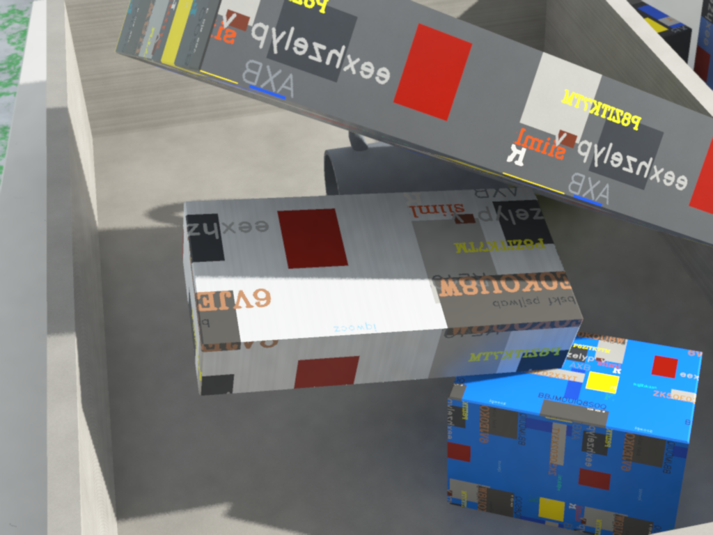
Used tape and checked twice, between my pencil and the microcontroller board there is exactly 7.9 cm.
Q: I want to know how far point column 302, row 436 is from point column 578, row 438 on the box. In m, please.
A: 0.17 metres
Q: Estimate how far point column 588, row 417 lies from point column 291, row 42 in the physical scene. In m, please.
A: 0.227 metres
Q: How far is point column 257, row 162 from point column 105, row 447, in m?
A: 0.333 metres
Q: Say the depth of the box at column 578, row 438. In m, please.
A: 0.571 metres
